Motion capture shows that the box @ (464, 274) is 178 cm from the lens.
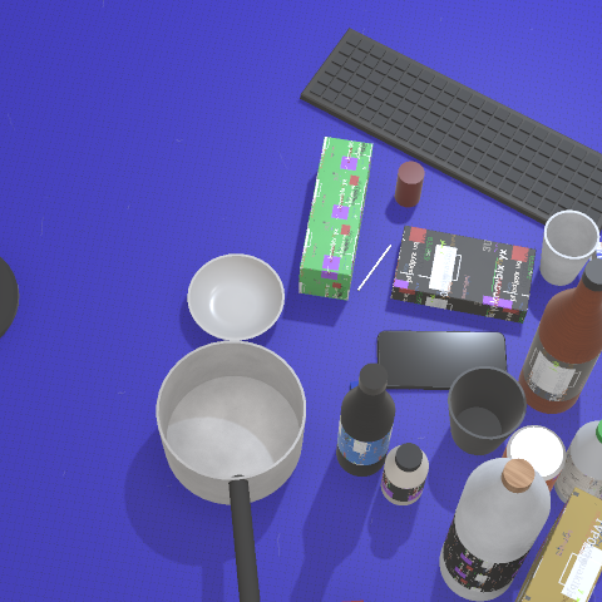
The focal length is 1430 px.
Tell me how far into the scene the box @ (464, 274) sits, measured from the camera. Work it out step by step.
Depth ≈ 178.0 cm, as given
No estimate is needed, so the answer is 178.0 cm.
